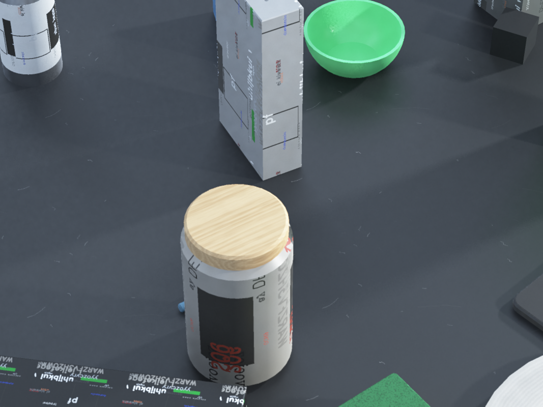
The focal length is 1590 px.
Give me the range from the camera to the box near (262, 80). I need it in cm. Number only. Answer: 128.1
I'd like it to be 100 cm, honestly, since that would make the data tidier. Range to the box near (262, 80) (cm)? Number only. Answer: 128.1
